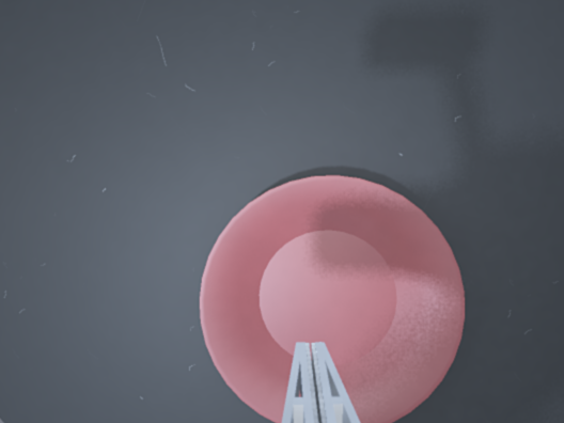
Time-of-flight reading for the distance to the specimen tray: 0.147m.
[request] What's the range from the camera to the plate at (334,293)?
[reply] 0.208m.
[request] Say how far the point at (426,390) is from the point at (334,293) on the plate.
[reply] 0.078m.
